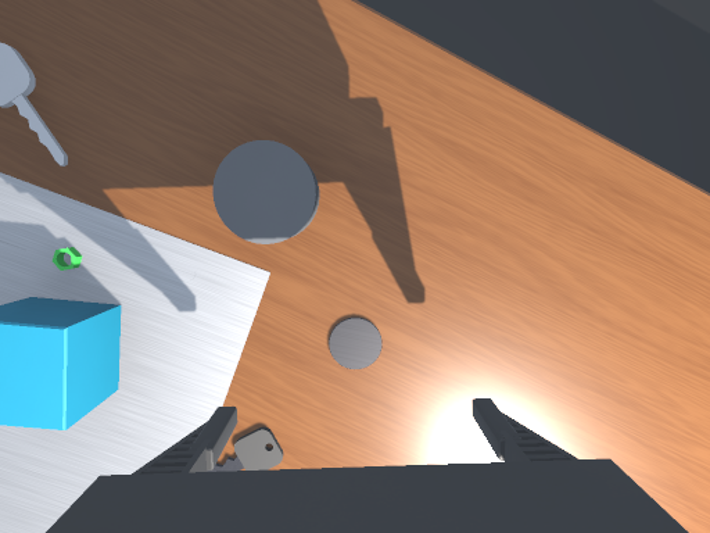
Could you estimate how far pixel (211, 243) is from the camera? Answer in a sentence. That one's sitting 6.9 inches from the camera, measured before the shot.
It's 6.9 inches, as stated.
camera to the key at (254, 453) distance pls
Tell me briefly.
7.2 inches.
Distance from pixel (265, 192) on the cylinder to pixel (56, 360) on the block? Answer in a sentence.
It comes to 3.4 inches.
